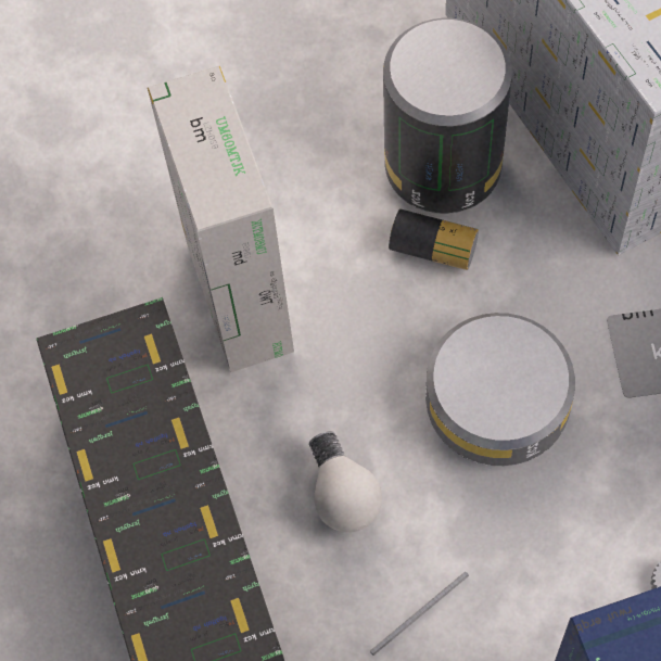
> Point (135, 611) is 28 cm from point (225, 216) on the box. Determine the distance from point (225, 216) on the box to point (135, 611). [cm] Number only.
28
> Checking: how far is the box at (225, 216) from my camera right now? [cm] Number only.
108.2
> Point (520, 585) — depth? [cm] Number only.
121
